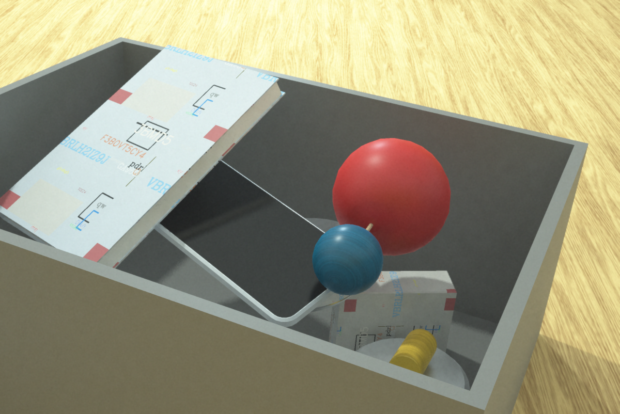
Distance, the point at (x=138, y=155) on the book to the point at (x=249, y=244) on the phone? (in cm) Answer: 10.2
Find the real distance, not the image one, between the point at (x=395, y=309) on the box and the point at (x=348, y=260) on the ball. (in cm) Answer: 12.4
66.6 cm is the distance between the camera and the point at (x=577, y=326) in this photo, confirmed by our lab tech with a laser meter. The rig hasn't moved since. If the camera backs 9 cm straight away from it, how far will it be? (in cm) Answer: 75.6
